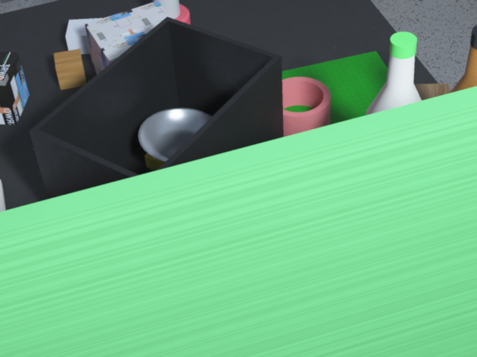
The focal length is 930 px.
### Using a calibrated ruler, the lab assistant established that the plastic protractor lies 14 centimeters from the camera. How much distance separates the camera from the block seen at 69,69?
The depth is 153 centimeters.

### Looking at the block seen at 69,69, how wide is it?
It measures about 4 centimeters.

